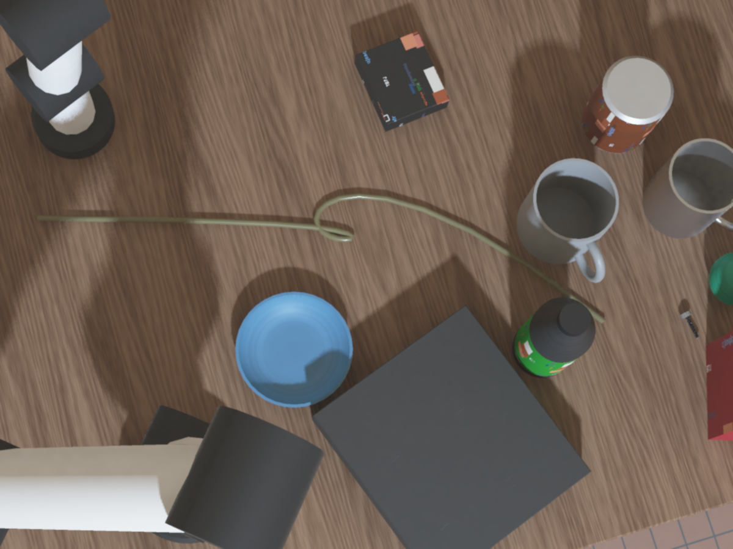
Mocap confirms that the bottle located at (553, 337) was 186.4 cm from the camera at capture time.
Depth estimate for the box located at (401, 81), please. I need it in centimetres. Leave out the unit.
208.9
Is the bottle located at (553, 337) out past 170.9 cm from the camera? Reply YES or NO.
YES
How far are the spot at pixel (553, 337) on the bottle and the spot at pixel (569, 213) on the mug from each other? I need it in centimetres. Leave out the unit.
29.1
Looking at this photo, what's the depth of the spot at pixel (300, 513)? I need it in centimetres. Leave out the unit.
198.7
